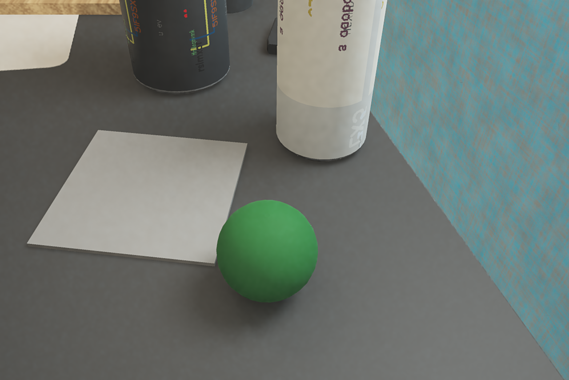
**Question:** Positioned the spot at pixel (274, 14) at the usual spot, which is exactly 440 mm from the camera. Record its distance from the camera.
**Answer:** 440 mm

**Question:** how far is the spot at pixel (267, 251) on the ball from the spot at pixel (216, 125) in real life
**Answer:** 142 mm

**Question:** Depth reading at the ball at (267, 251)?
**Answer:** 203 mm

